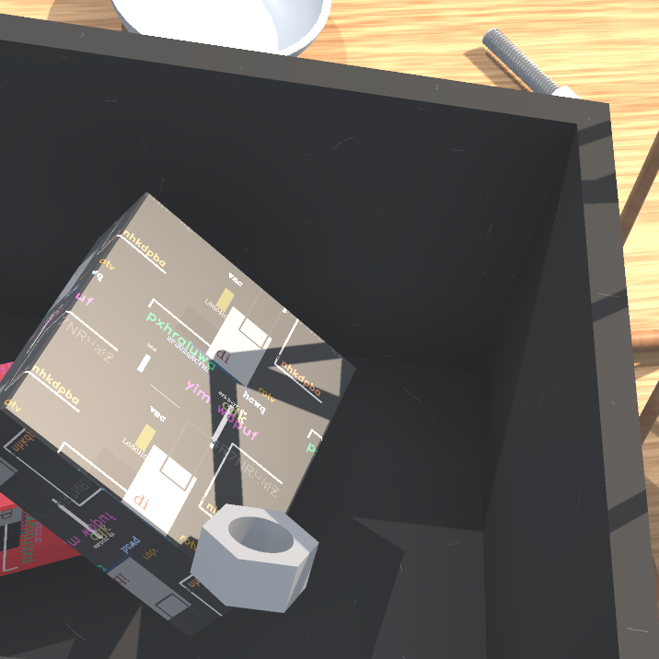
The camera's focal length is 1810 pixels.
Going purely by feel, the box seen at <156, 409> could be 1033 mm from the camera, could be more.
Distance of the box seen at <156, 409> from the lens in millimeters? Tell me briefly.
About 466 mm.
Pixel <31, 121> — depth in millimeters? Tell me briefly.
Roughly 506 mm.
